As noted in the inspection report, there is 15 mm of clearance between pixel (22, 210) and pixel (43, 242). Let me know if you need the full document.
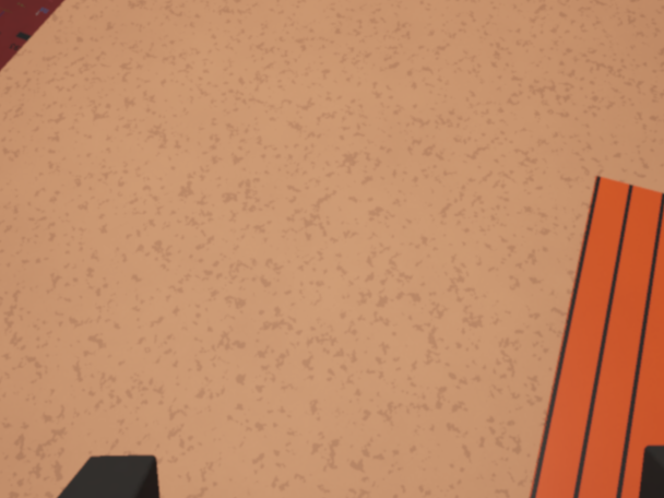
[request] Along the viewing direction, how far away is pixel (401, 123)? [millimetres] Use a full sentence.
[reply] Pixel (401, 123) sits 194 mm from the camera.
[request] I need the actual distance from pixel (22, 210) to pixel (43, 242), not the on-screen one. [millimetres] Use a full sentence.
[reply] The straight-line distance between pixel (22, 210) and pixel (43, 242) is 15 mm.
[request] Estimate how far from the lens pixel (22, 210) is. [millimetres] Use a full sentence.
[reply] The camera is separated from pixel (22, 210) by 186 mm.
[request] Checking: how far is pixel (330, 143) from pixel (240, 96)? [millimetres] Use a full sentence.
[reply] The segment joining pixel (330, 143) and pixel (240, 96) has a length of 37 mm.
